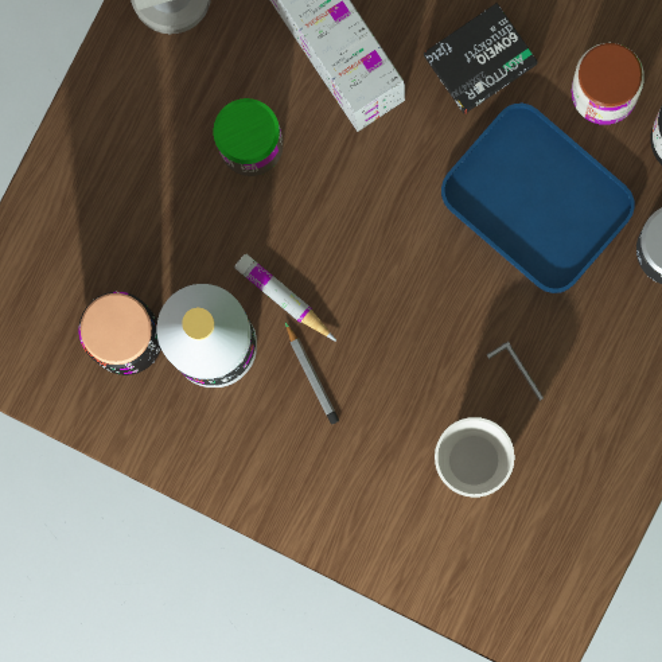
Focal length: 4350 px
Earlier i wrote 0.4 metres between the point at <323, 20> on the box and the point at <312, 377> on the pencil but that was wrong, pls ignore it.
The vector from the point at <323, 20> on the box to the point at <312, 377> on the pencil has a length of 0.38 metres.
